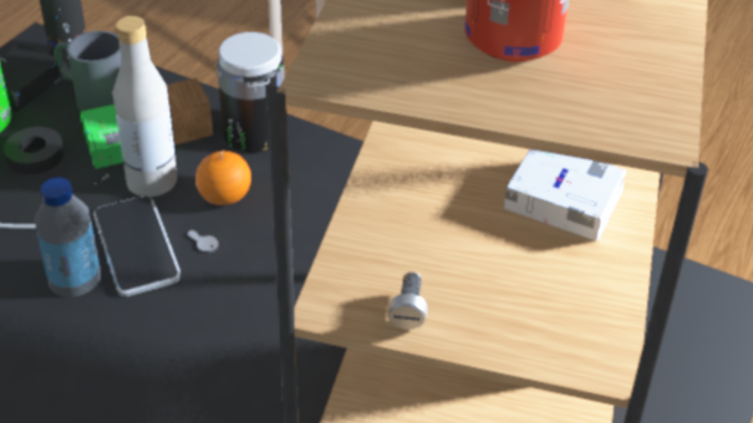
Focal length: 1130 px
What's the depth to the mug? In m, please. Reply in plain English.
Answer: Somewhere near 1.433m.
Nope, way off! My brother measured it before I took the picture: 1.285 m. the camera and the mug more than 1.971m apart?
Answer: no
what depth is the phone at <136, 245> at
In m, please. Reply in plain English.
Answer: Depth: 1.154m.
